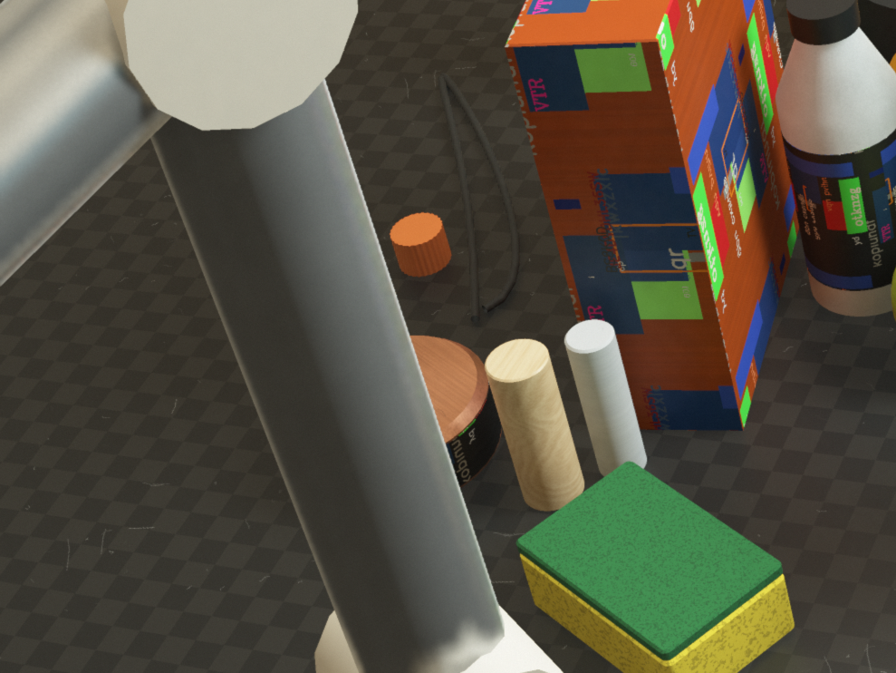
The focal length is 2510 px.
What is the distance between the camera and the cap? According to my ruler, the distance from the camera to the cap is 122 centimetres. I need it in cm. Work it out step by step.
Distance from the camera = 122.0 cm (from the question)
So the depth is 122.0 cm.
